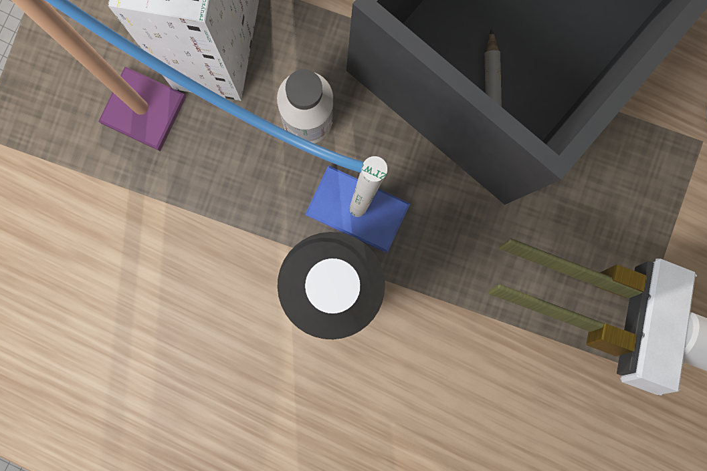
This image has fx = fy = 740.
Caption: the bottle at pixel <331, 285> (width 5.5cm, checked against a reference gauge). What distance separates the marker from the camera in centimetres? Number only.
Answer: 51.8
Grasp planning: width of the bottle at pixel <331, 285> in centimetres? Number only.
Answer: 5.5
